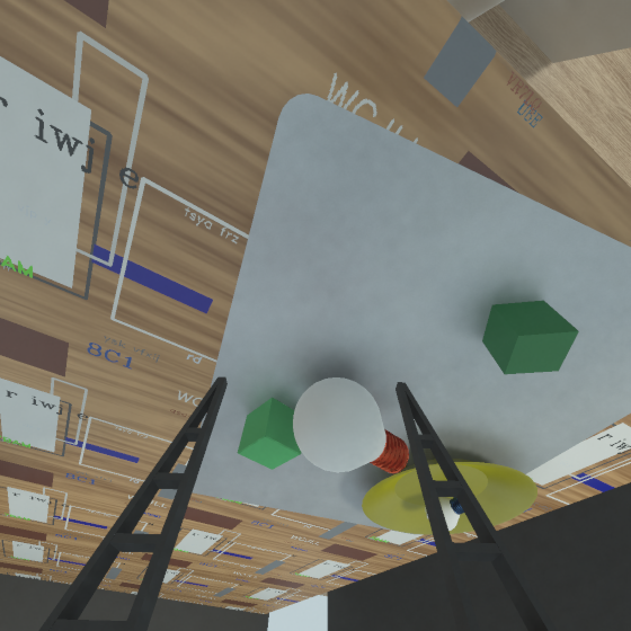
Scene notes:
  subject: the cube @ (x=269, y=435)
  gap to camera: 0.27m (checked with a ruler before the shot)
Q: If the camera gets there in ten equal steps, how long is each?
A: 0.027m
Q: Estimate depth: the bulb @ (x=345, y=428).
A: 0.221m
